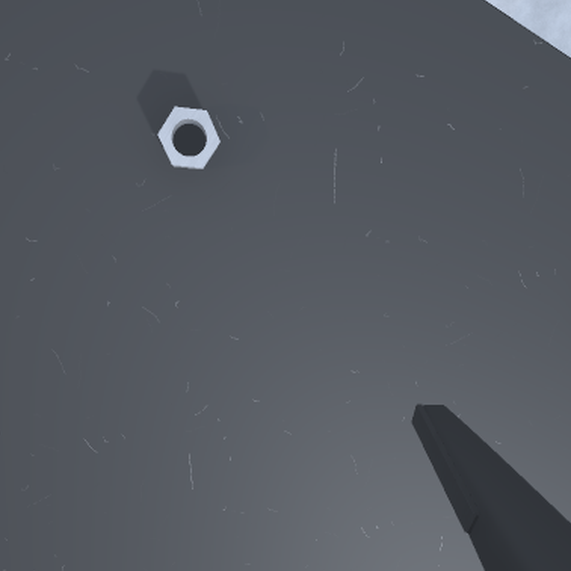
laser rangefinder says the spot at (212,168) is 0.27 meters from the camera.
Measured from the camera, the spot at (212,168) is 0.27 meters away.
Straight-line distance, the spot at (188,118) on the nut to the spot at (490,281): 0.25 meters.
